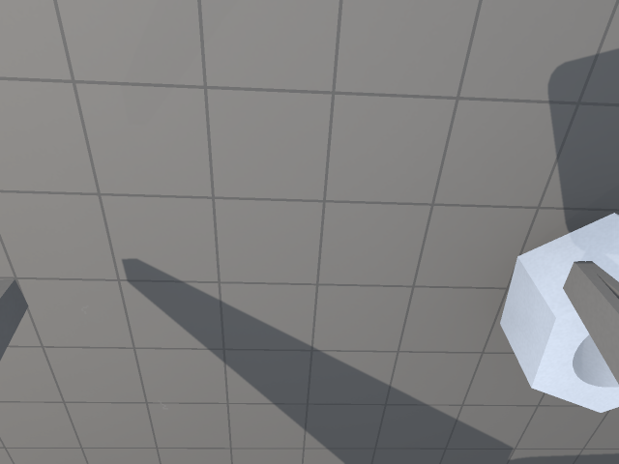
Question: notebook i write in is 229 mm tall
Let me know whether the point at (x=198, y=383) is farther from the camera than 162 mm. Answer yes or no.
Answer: no

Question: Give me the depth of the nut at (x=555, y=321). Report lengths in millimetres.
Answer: 97

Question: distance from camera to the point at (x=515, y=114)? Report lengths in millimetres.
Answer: 93

